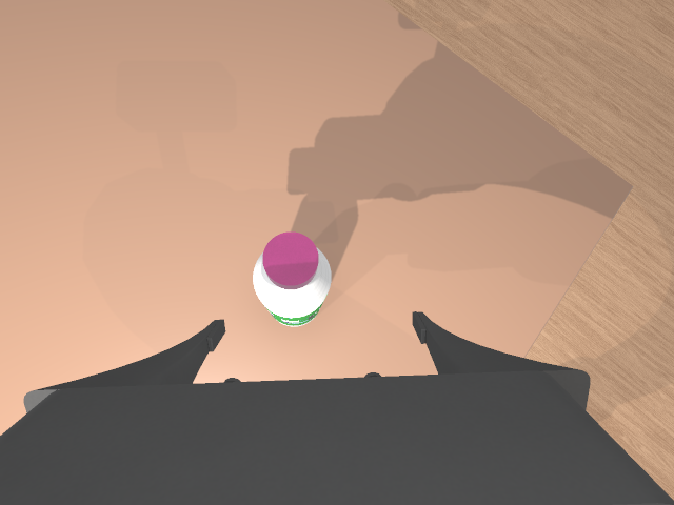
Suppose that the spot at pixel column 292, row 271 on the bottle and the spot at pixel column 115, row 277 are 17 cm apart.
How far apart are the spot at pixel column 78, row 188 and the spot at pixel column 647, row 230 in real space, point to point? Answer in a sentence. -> It comes to 122.3 cm.
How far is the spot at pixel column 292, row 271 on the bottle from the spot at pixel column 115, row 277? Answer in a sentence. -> It comes to 17 cm.
